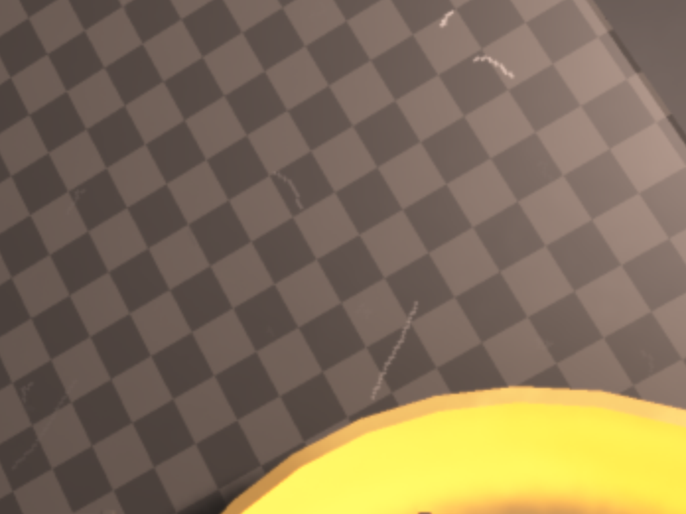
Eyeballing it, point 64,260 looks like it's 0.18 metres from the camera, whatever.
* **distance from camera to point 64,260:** 0.23 metres
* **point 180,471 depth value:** 0.22 metres
